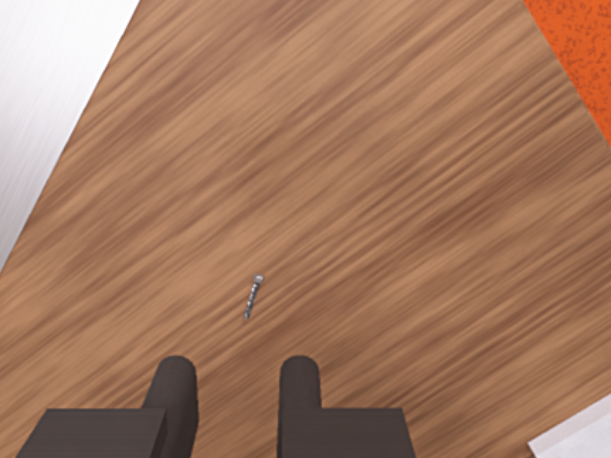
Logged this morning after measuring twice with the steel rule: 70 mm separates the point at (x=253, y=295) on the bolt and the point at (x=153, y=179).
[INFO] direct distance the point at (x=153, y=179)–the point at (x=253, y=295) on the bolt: 70 mm.
